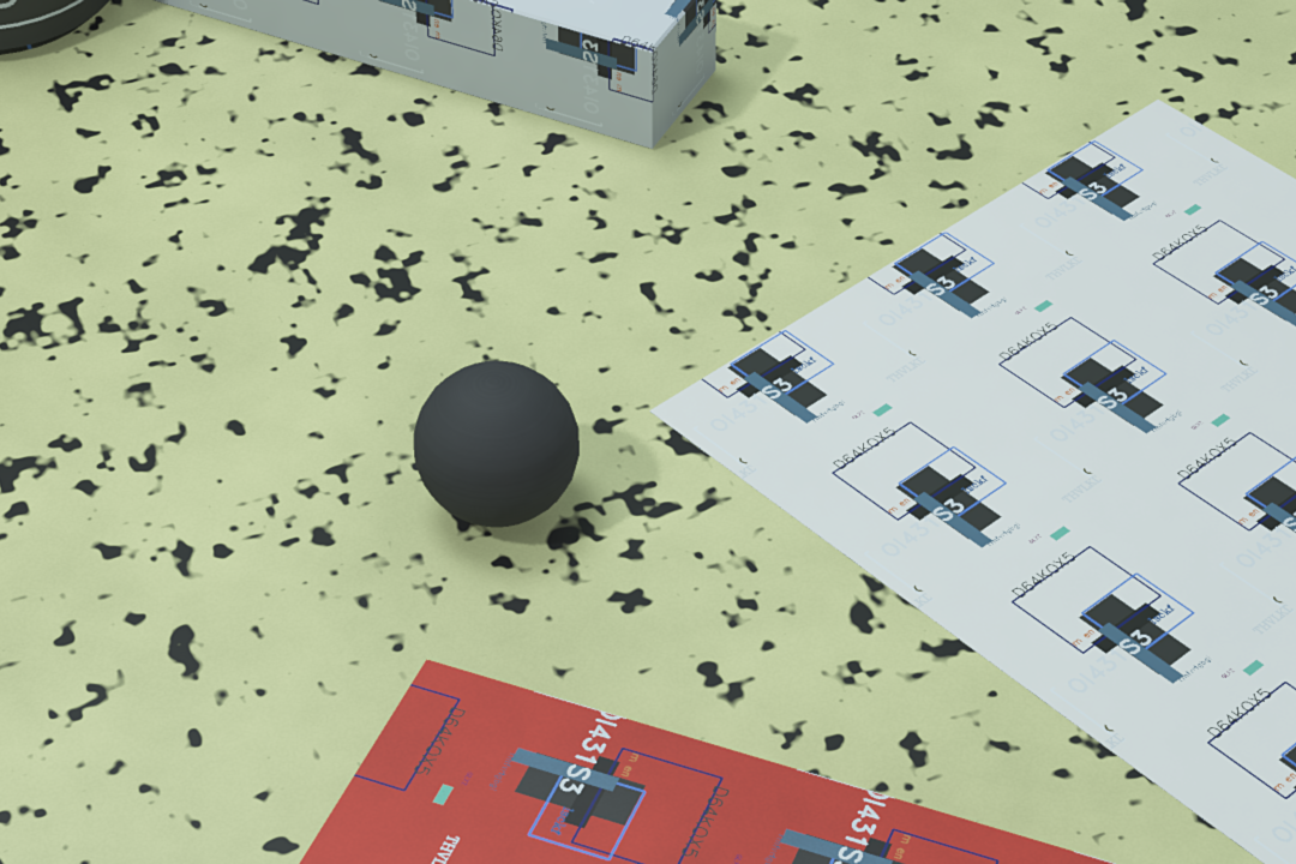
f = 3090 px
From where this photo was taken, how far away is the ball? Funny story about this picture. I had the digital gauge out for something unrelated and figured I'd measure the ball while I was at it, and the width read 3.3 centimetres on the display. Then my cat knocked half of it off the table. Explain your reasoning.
True size ~ 3.3 cm (as stated)
Opposite edges: (414, 444), (579, 444)
Size in the image = 579 - 414 = 165 px
Depth = focal length * true size / size in the image = 3090 * 3.3 / 165 = 61.8 cm
